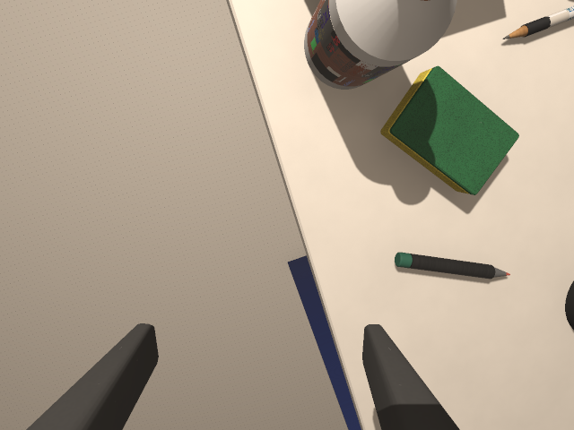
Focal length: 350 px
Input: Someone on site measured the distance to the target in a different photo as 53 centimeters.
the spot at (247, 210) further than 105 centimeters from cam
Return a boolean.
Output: true
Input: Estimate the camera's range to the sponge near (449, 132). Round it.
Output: 28 centimeters
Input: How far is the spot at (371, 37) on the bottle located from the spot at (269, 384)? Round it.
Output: 145 centimeters
